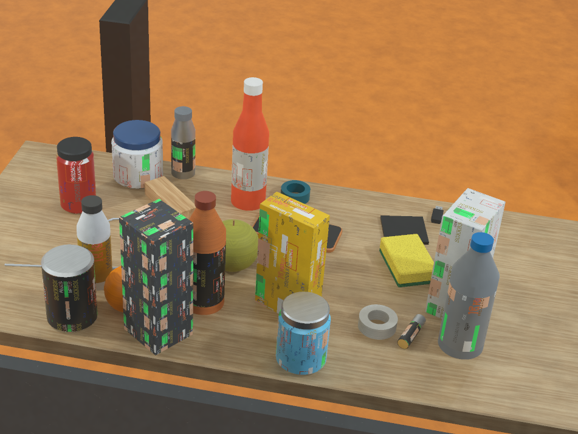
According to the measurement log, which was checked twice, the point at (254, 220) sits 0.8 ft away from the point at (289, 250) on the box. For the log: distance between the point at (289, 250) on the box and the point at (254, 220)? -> 0.8 ft.
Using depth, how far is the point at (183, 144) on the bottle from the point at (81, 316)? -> 1.2 ft.
